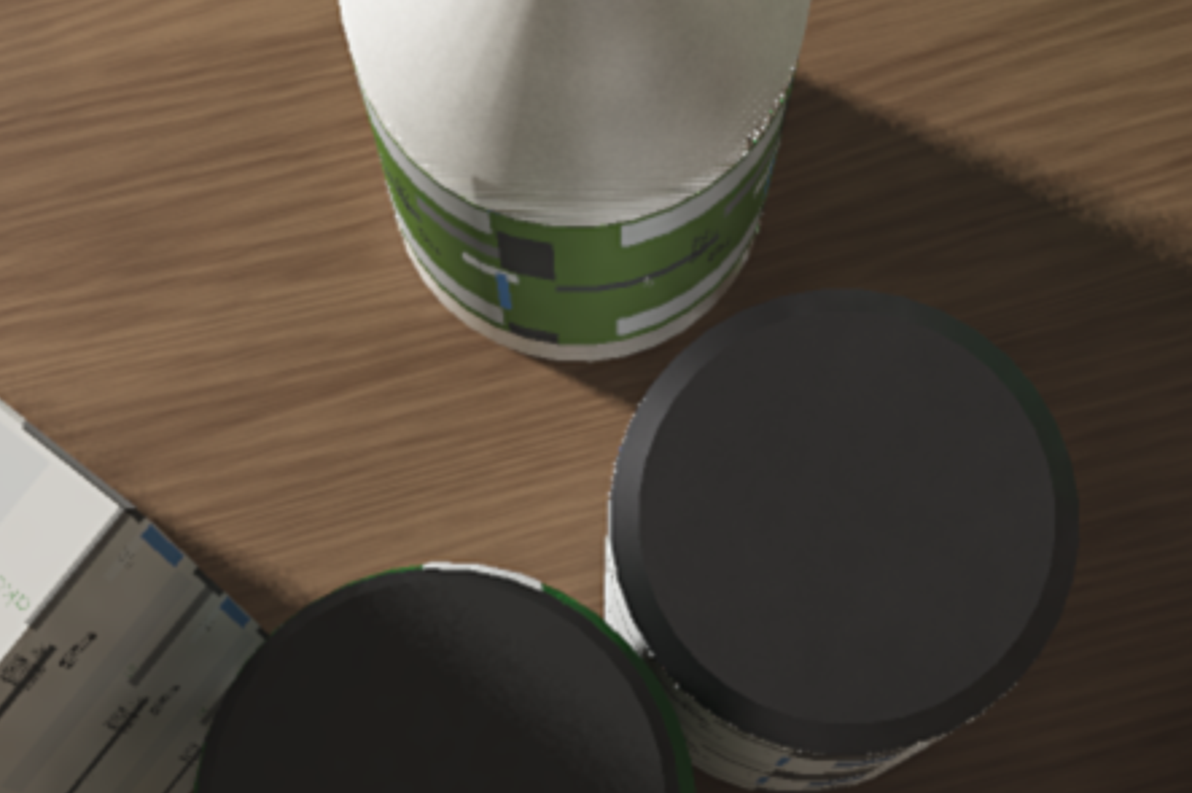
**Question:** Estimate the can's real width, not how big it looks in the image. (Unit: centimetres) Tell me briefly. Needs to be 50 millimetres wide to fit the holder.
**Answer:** Somewhere near 6.6 cm.

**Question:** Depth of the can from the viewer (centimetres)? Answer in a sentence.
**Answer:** It's about 42.8 cm away.

